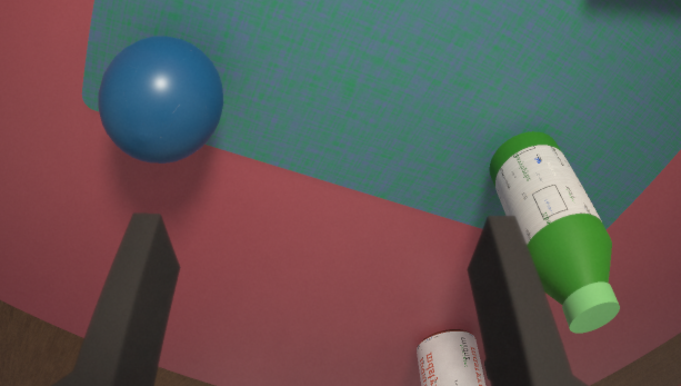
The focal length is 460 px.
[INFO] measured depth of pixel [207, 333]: 18 in
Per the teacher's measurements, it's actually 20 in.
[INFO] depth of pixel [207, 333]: 20 in
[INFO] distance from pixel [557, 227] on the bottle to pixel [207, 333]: 16 in
